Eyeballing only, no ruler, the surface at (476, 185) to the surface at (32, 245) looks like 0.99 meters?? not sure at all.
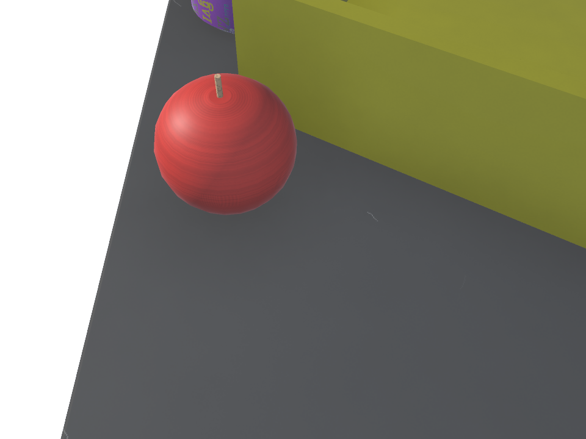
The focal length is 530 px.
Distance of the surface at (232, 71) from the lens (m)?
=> Looks like 0.306 meters.
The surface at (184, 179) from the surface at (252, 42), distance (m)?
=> My estimate is 0.081 meters.
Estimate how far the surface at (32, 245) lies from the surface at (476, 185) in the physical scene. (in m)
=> Roughly 1.075 meters in a straight line.
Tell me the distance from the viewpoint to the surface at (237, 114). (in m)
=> The camera is 0.207 meters from the surface at (237, 114).
